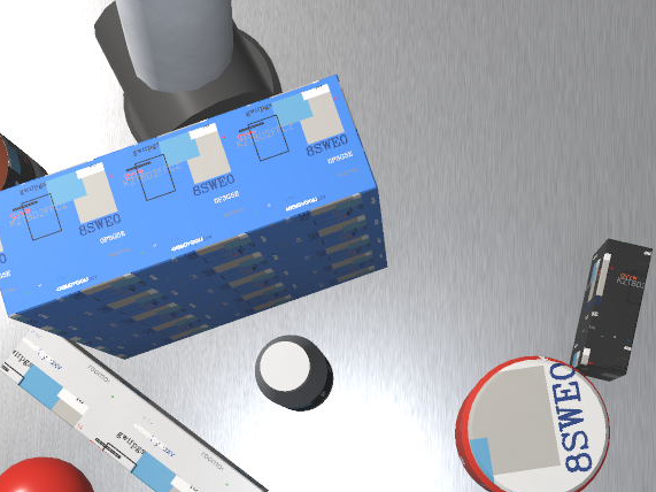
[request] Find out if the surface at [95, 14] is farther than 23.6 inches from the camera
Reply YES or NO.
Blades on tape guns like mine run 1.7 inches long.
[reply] YES
